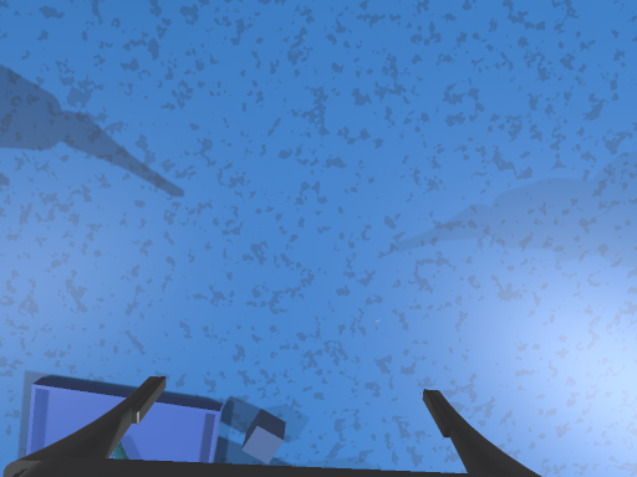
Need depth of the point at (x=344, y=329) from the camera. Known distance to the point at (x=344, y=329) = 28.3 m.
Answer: That 28.3 m doesn't fit this picture. I'd estimate 28.3 centimetres.
